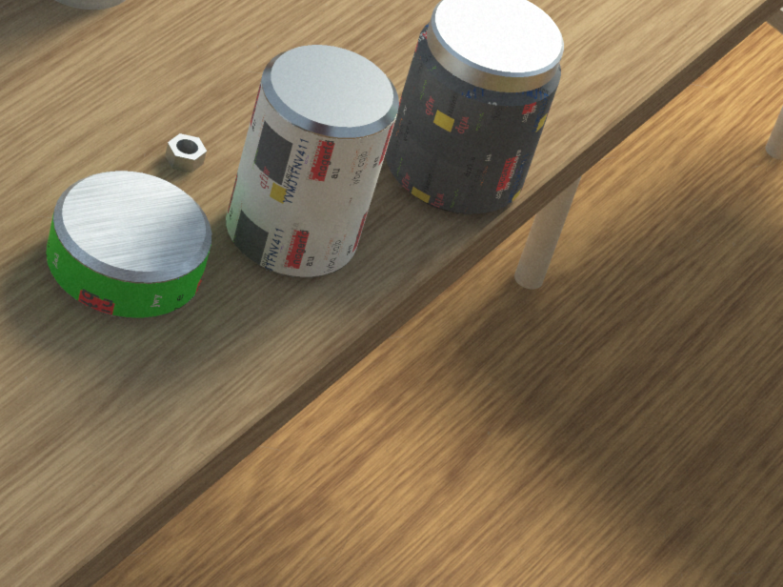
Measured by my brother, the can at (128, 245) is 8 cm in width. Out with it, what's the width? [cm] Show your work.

Actual span ≈ 8.0 cm (given)
No estimate is needed, so the answer is 8.0 cm.
